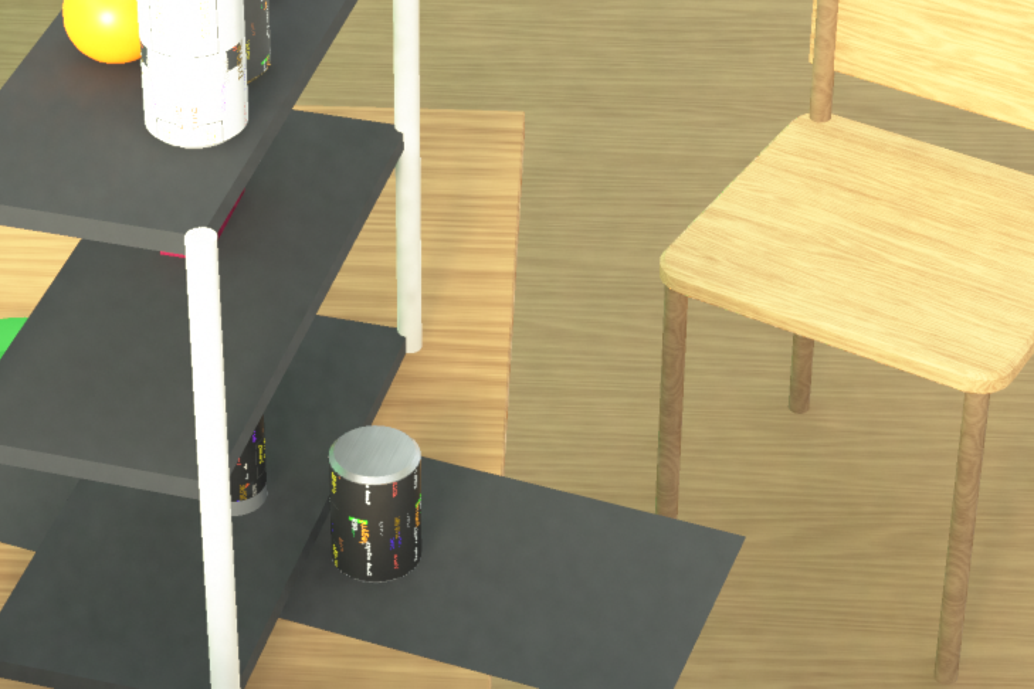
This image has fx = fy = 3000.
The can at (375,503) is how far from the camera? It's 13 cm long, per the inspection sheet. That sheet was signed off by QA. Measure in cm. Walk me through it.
True span ≈ 13.0 cm (your figure)
Edge pixels: (375, 426), (375, 581)
Span in pixels = 581 − 426 = 155 px
Depth = focal length × true span ÷ span in pixels = 3000 × 13.0 ÷ 155 = 251.6 cm
